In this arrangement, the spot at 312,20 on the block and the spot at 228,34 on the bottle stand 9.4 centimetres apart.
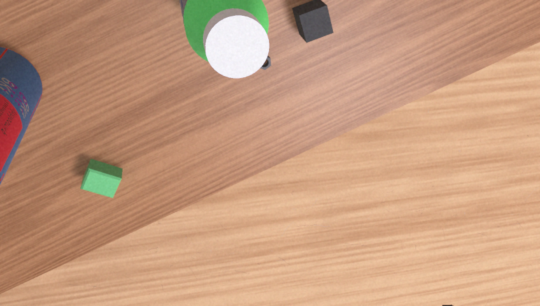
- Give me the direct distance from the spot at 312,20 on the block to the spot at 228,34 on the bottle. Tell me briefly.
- It comes to 9.4 centimetres.
